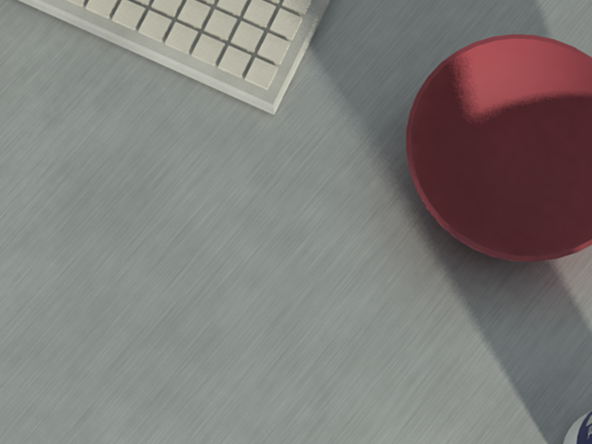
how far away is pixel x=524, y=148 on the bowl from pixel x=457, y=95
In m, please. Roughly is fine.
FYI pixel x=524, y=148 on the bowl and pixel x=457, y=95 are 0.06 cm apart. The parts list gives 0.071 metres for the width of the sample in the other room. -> 0.06 cm can't be right. It looks like about 0.06 metres.
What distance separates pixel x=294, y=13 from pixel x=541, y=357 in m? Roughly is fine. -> 0.27 metres
